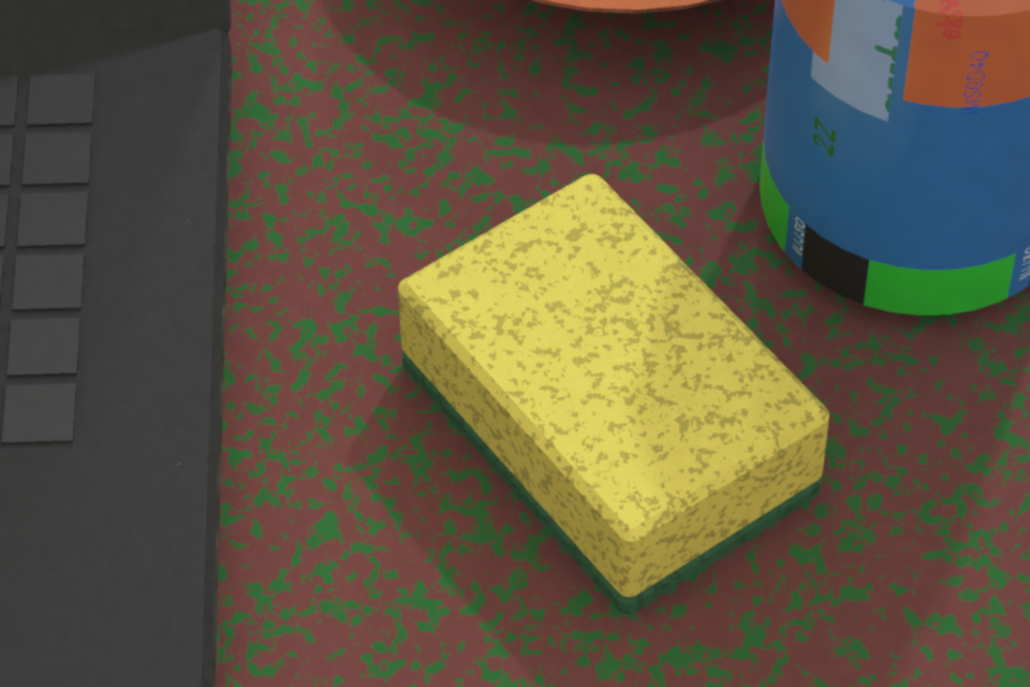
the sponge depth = 710mm
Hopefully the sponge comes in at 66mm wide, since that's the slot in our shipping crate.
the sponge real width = 64mm
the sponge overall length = 93mm
